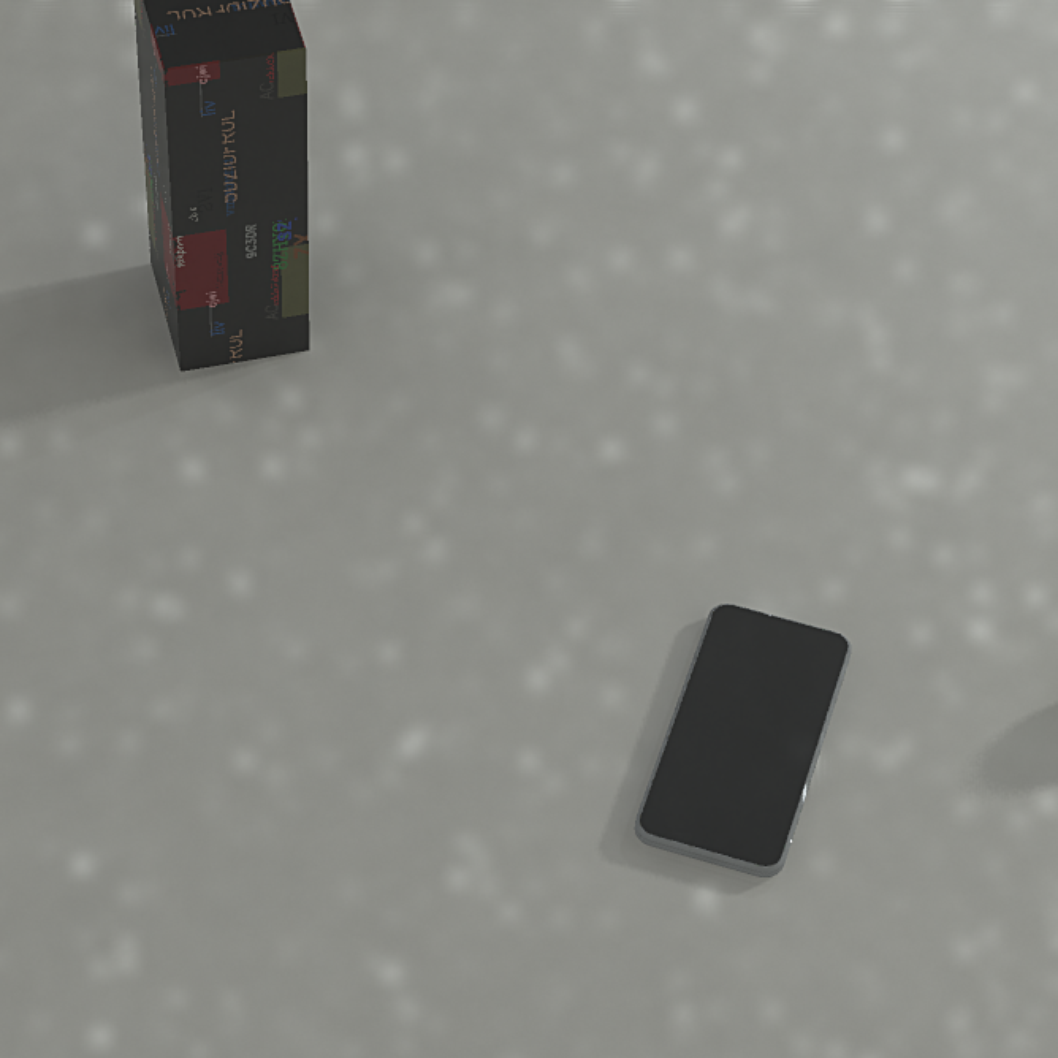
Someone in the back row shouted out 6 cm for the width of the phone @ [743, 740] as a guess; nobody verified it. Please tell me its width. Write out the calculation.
Depth ≈ 150.3 cm
Edge pixels: (671, 716), (816, 762)
Size in pixels = √((816 - 671)² + (762 - 716)²) = 152 px
Focal length ≈ 3180 px
Actual size = depth · size in pixels / focal length = 150.3 · 152 / 3180 = 7.2 cm
